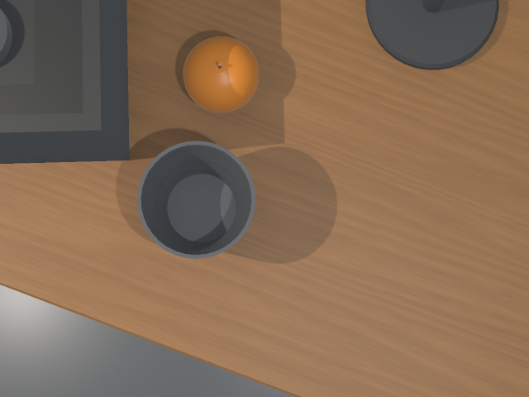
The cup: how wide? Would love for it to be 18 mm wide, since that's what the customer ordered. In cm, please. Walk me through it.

Depth ≈ 85.1 cm
Edge pixels: (154, 158), (237, 241)
Size in the image = sqrt((237 - 154)^2 + (241 - 158)^2) = 117 px
Focal length ≈ 1100 px
Real size = depth * size in the image / focal length = 85.1 * 117 / 1100 = 9.1 cm
